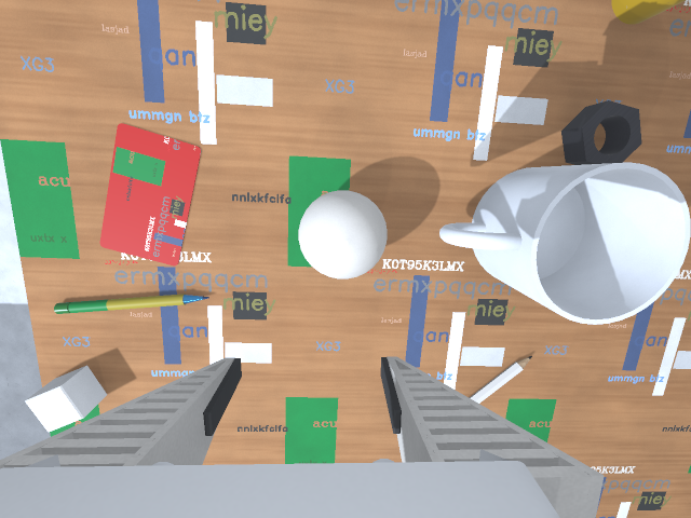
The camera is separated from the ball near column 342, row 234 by 19 centimeters.
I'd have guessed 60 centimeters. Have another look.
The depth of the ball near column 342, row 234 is 19 centimeters.
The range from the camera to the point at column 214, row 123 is 23 centimeters.
